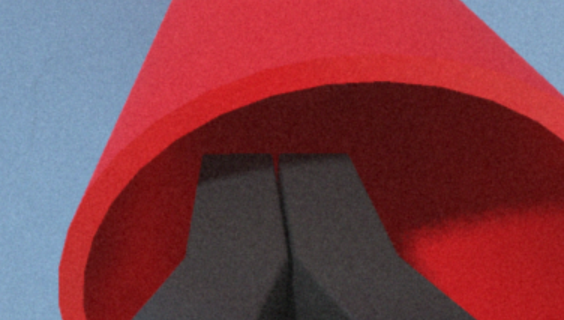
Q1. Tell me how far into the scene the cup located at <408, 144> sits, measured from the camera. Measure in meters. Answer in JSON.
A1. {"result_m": 0.152}

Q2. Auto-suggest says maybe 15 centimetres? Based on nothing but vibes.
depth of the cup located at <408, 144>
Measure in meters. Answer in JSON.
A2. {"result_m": 0.152}

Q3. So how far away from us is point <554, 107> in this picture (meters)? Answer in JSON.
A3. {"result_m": 0.081}

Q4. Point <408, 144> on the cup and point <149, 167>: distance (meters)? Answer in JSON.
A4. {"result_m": 0.052}

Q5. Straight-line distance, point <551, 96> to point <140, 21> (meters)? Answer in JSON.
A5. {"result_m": 0.106}

